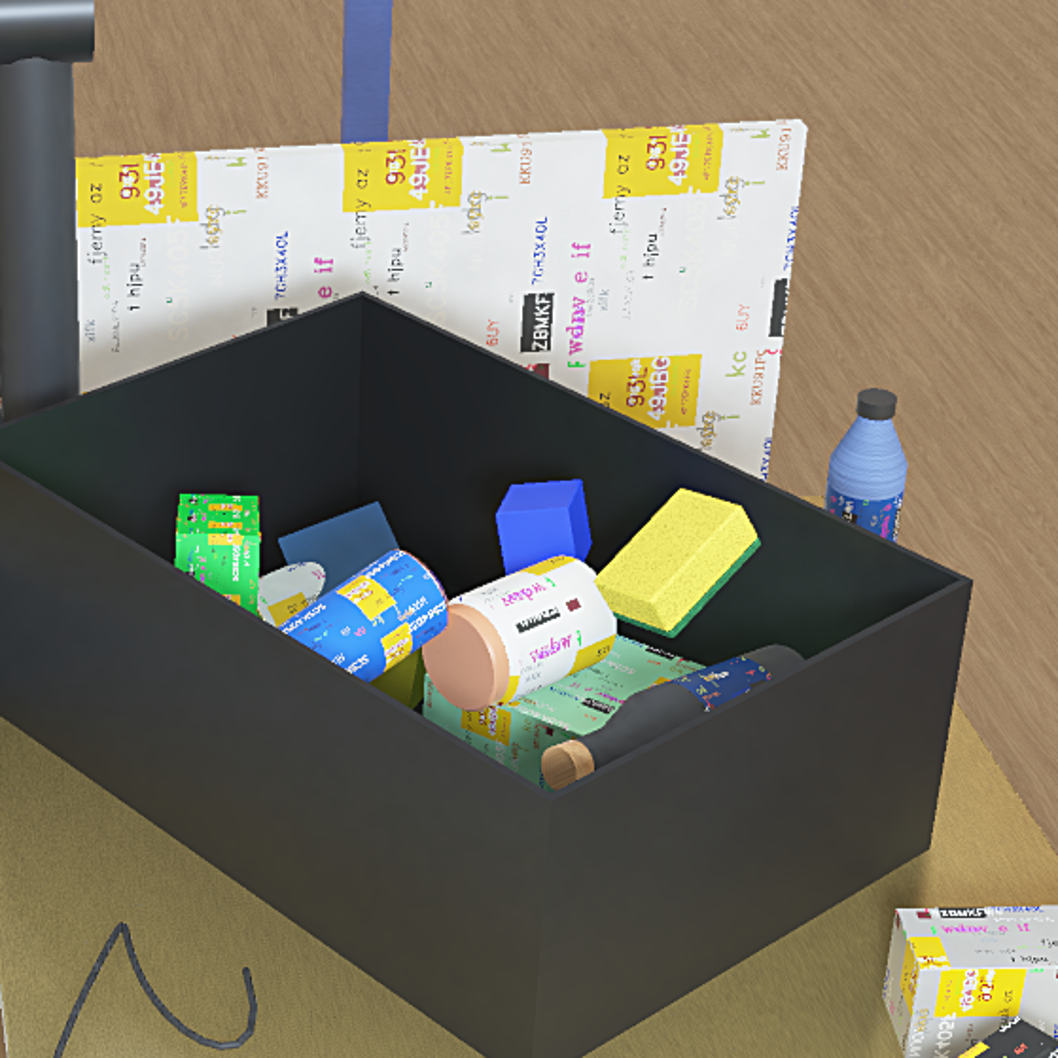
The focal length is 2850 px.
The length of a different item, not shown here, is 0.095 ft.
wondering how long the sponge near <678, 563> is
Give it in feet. 0.4 ft
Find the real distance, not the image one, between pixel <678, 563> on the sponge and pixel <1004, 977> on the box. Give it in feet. 1.2 ft
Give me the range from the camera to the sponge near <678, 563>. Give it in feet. 6.4 ft
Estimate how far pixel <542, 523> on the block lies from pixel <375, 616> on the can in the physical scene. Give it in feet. 0.6 ft
